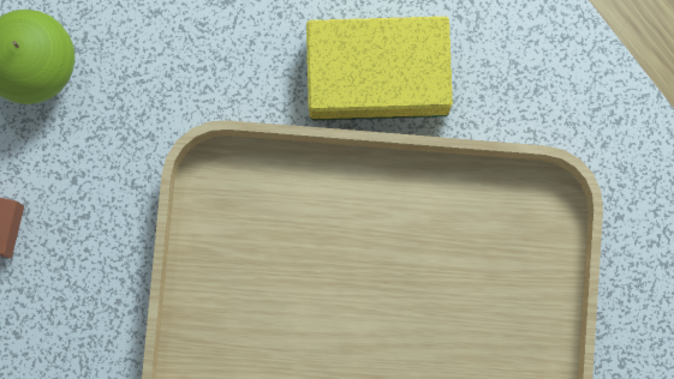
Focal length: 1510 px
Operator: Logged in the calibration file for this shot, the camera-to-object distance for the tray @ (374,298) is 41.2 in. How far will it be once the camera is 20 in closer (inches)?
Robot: 21.2 in
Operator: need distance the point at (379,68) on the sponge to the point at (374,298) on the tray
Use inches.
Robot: about 6.2 in
